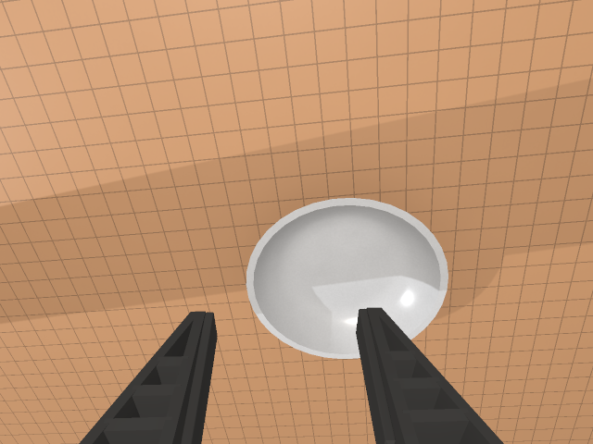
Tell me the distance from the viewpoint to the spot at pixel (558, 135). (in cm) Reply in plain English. Looks like 15.7 cm.
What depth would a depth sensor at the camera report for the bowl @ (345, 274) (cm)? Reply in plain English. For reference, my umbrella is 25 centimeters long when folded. Approximately 18.7 cm.
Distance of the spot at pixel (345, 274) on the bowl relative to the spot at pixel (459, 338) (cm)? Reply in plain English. About 7 cm.
